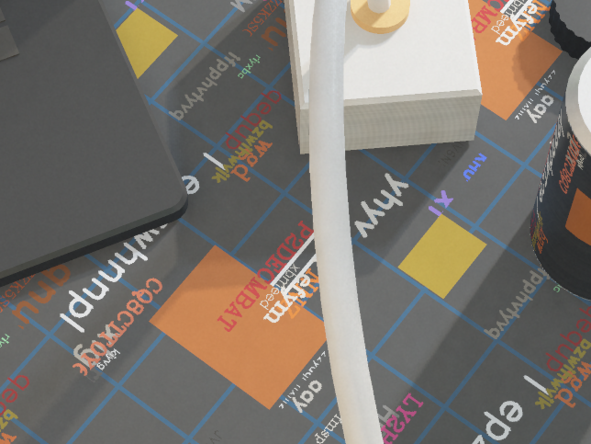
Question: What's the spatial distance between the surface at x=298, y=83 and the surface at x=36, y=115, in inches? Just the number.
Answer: 4.7

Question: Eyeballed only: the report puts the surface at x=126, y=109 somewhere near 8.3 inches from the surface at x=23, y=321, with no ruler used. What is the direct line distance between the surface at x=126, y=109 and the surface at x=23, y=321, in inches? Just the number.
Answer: 4.1

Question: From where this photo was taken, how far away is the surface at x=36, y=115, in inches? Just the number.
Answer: 31.8

